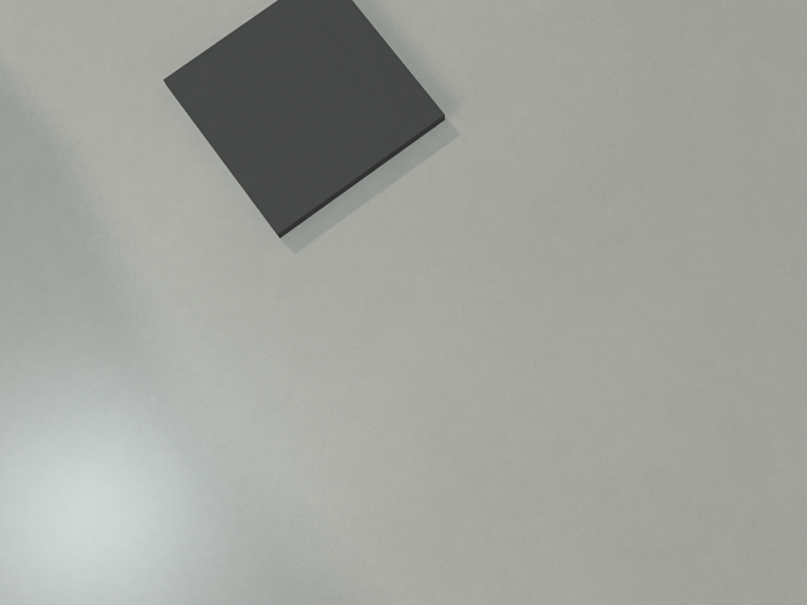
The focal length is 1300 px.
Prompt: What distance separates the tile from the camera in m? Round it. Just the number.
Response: 0.3

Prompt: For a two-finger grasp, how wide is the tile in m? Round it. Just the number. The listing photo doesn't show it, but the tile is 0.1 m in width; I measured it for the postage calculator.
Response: 0.1

